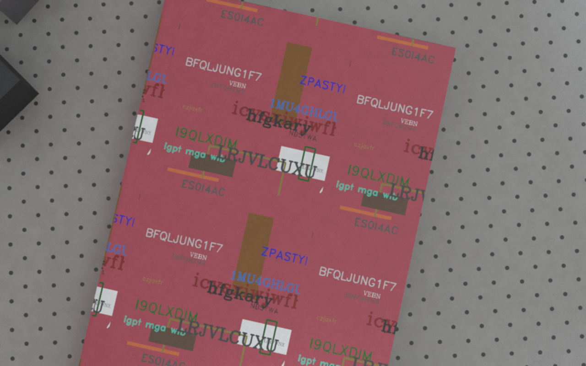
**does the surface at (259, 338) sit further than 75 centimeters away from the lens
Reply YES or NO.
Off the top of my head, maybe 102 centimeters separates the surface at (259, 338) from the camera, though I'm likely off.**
NO.

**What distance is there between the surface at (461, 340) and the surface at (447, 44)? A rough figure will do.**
17 centimeters.

